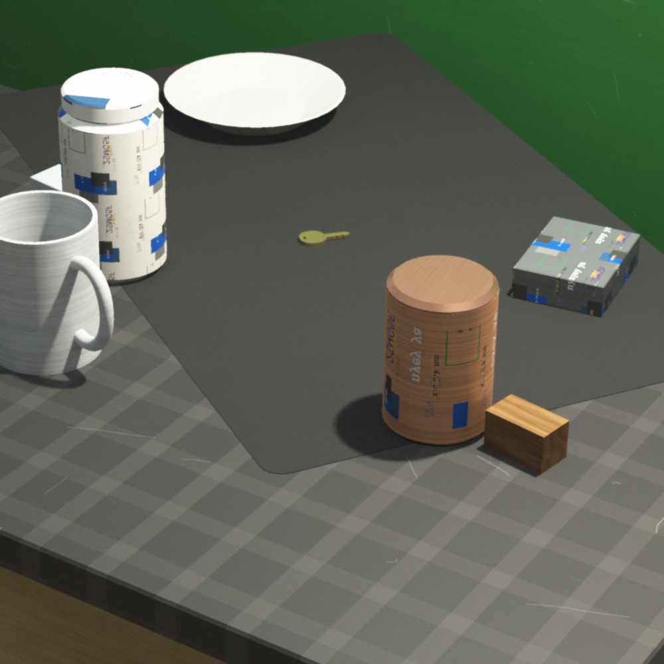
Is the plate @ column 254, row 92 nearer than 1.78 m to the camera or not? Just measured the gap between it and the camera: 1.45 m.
Yes
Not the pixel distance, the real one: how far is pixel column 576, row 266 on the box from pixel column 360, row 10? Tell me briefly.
Straight line: 0.45 m.
